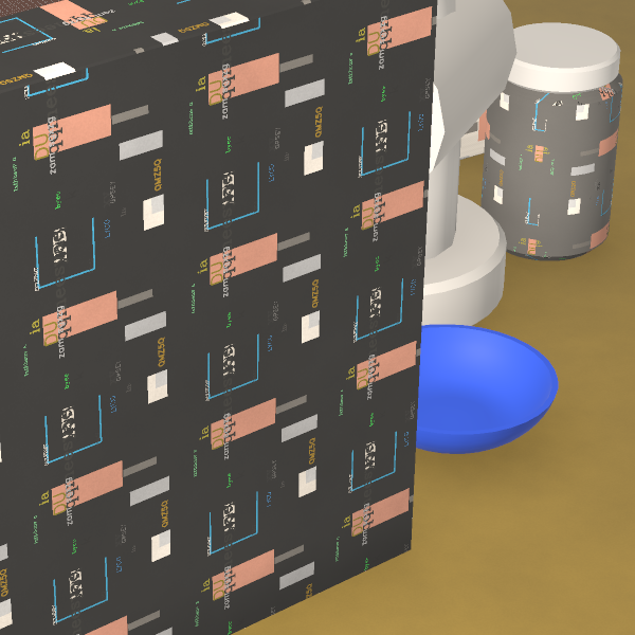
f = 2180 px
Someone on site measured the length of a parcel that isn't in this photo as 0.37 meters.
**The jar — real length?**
Approximately 0.133 meters.

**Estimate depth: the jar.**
Approximately 1.19 meters.

